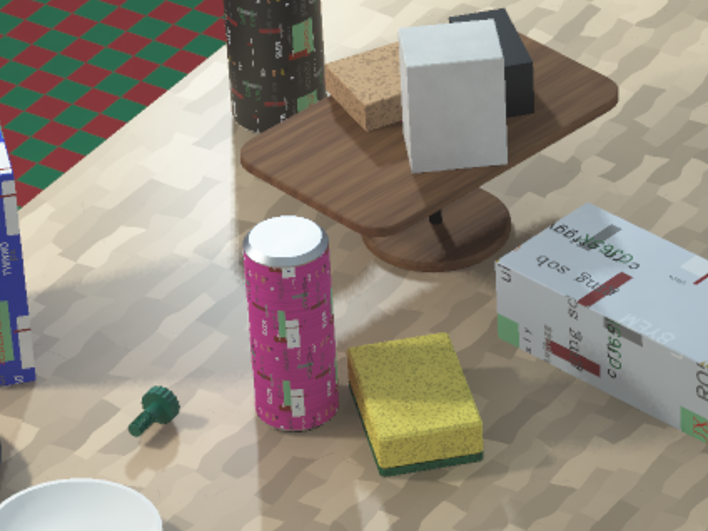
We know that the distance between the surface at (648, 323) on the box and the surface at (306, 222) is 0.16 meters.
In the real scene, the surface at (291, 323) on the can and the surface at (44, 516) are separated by 0.14 meters, point to point.
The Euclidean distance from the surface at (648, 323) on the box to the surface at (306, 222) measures 0.16 meters.
